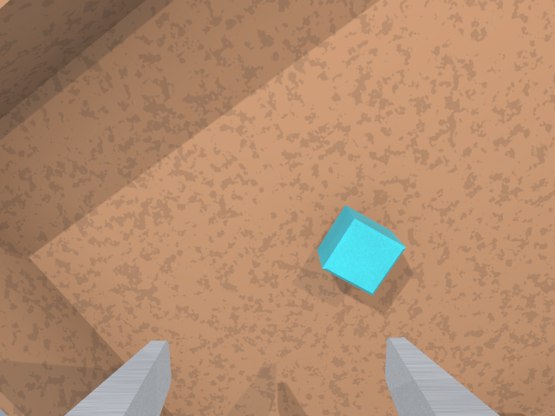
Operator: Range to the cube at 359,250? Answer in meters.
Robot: I'd estimate 0.15 meters.
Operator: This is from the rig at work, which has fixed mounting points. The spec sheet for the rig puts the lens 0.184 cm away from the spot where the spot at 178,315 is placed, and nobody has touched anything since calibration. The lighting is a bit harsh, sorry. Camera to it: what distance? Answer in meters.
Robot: It looks closer to 0.184 meters, so I'd double-check that 0.184 cm.
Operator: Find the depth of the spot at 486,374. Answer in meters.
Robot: 0.191 meters or so.
